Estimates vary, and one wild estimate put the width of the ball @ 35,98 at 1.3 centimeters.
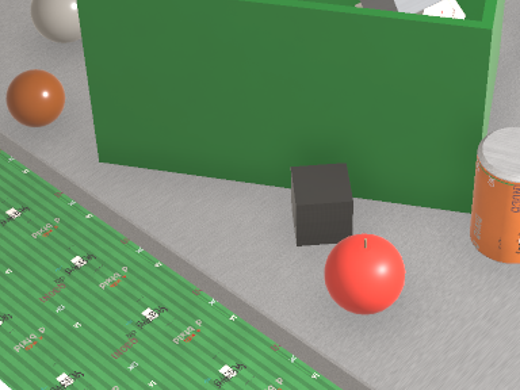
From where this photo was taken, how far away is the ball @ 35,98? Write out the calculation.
Real size: about 5.8 cm
Edge pixels: (6, 98), (64, 98)
Size in pixels = 64 - 6 = 58 px
Focal length: about 1310 px
Depth = focal length * real size / size in pixels = 1310 * 5.8 / 58 = 131.0 cm
